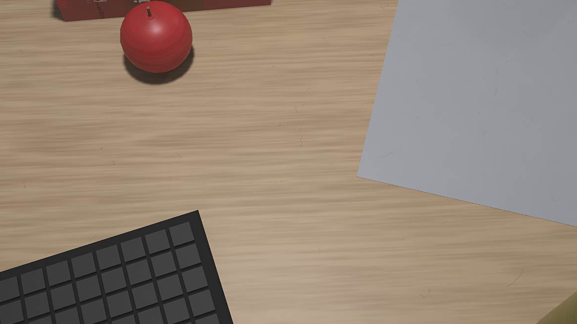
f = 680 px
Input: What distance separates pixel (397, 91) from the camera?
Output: Around 59.6 cm.
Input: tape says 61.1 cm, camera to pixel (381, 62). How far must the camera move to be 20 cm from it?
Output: 41.1 cm.
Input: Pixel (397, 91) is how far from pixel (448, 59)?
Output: Around 5.9 cm.
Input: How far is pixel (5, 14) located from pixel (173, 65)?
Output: Around 18.7 cm.
